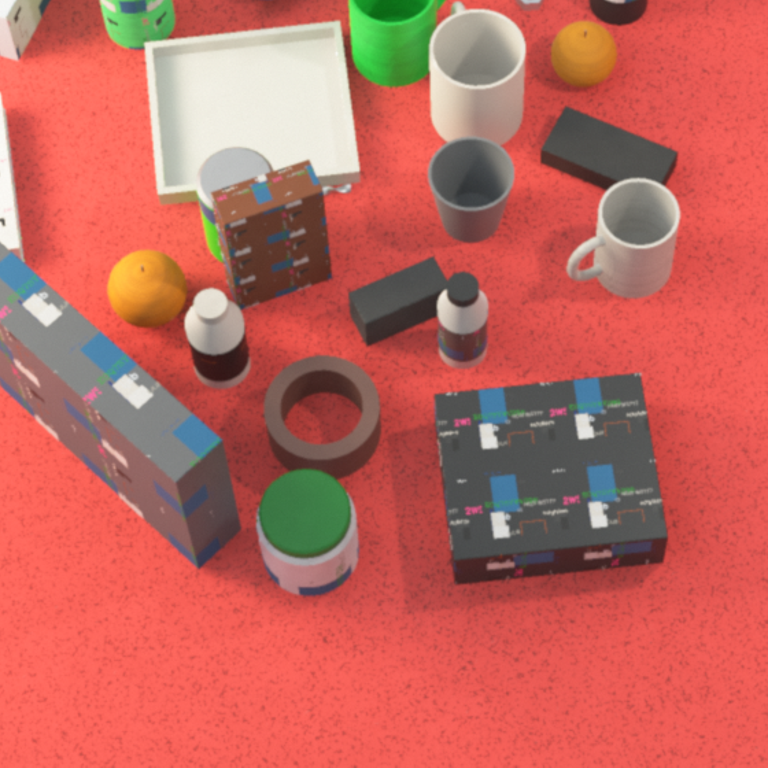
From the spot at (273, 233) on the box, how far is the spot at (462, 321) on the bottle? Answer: It's about 0.6 feet.
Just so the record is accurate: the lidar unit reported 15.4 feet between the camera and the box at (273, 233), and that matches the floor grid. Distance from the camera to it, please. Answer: It's 15.4 feet away.
